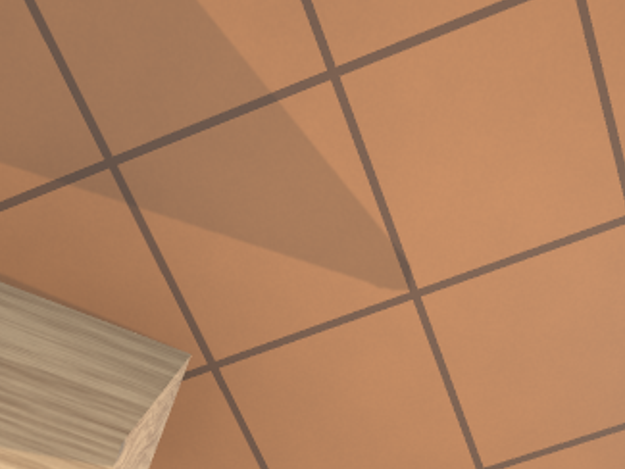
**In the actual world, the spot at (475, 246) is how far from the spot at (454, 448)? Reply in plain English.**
Around 0.05 m, point to point.

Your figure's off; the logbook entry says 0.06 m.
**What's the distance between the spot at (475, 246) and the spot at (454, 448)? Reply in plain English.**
According to the information above, 0.06 m.

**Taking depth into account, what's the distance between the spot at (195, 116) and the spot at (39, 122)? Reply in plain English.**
0.04 m

